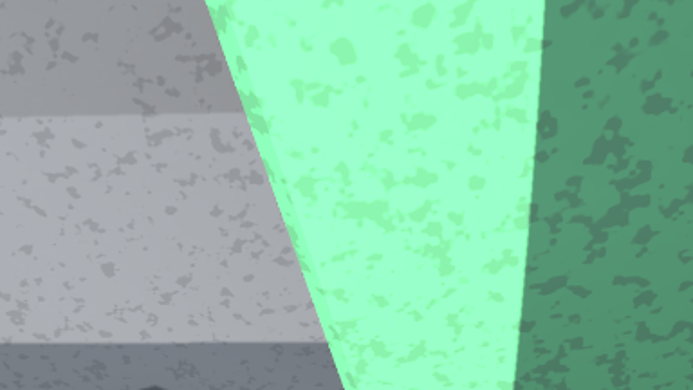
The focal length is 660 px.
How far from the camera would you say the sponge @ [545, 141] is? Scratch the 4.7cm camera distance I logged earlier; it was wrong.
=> Roughly 3.6cm
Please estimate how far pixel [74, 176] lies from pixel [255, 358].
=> Roughly 3.9cm
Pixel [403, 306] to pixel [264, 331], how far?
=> Roughly 5.5cm
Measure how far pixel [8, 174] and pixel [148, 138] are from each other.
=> Roughly 1.8cm
